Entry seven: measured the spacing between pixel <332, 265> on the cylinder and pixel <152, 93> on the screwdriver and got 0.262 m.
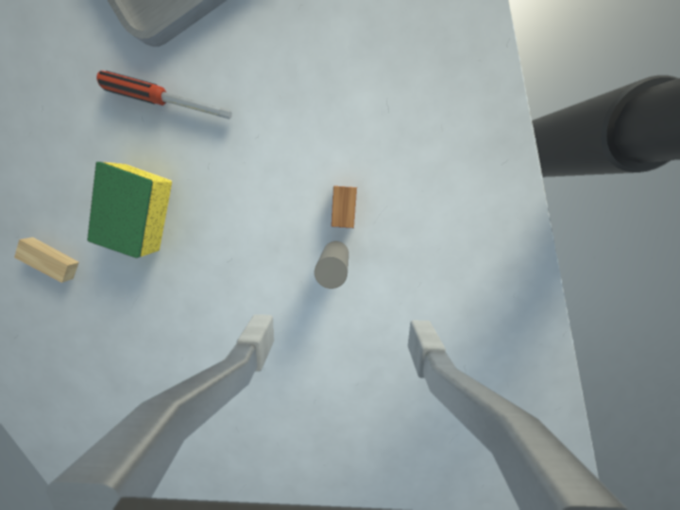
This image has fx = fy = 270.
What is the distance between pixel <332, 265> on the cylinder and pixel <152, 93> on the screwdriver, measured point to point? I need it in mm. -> 262 mm
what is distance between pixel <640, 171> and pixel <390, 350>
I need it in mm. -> 336 mm
